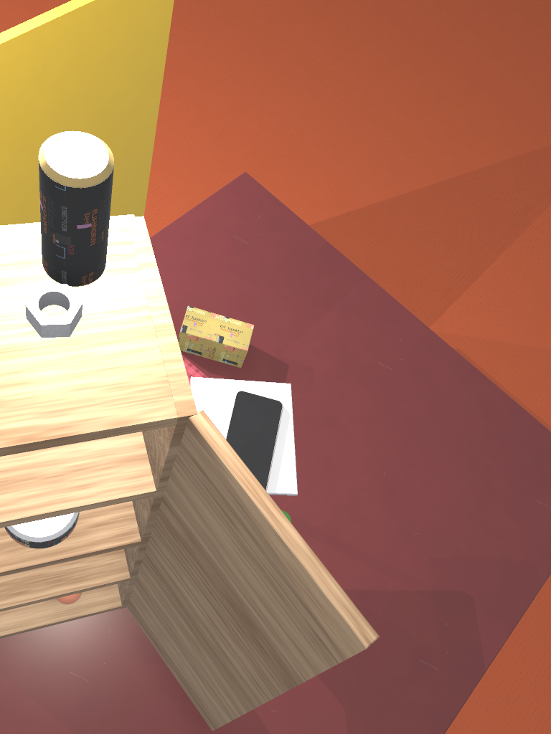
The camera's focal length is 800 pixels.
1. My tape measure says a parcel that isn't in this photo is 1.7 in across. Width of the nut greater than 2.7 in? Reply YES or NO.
NO
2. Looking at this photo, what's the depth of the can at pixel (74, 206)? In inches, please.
22.9
